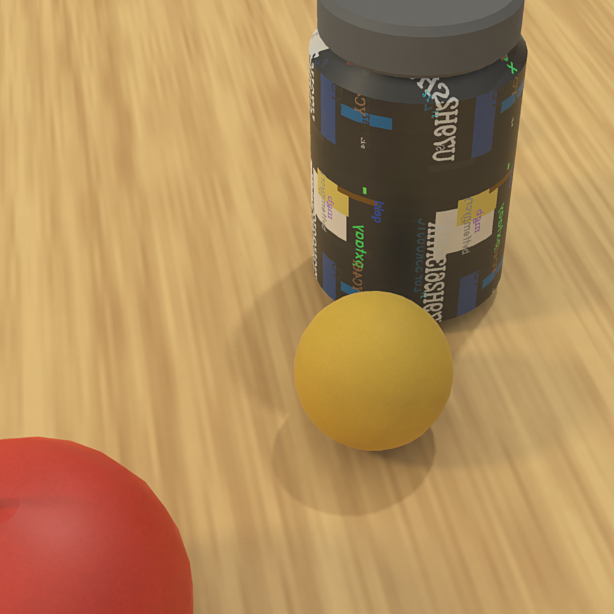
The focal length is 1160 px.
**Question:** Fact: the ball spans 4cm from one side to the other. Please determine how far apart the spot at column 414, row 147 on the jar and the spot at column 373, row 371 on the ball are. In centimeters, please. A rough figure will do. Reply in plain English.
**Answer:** Straight line: 6cm.

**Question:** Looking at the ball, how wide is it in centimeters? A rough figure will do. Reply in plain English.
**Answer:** Based on your figure, 4cm.

